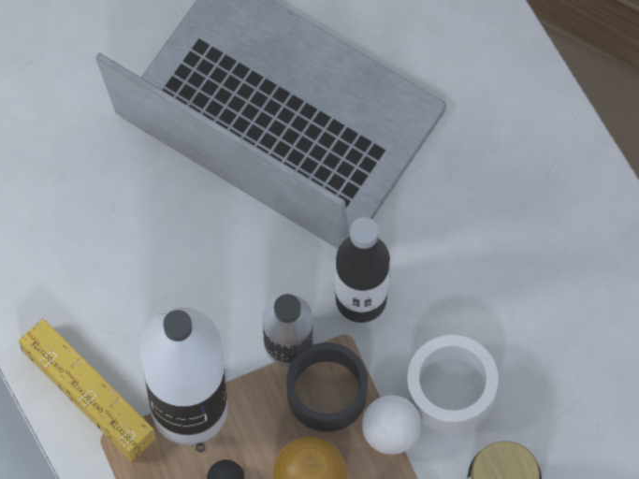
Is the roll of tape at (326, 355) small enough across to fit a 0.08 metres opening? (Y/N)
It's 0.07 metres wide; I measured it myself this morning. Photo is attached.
Y
